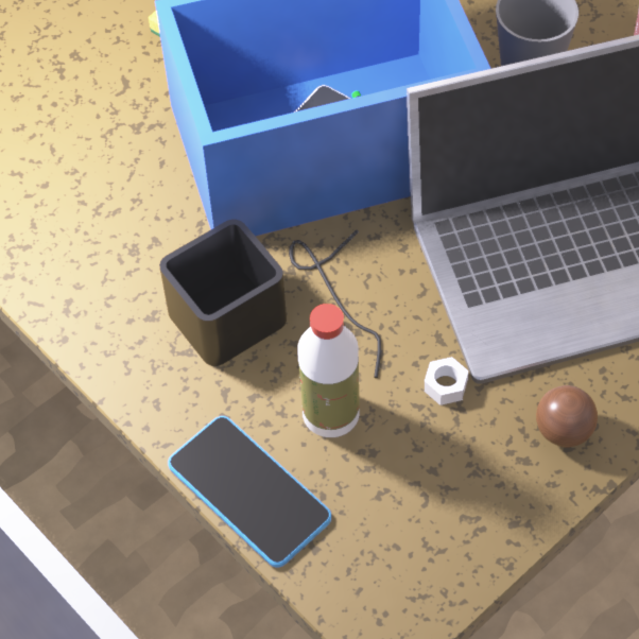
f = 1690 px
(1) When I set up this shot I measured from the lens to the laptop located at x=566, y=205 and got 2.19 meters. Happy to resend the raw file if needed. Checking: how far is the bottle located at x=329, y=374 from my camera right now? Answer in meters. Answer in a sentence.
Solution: That's 1.88 meters.
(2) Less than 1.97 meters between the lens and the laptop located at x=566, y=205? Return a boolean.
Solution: false
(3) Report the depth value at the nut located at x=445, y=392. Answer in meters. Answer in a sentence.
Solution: It's 2.01 meters away.
